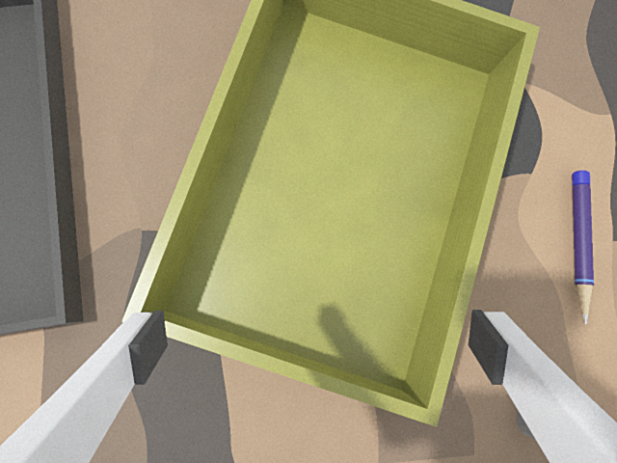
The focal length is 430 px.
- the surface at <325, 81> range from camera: 25.9 centimetres
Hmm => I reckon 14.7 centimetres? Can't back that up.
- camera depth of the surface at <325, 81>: 25.9 centimetres
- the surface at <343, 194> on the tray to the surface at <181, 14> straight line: 15 centimetres
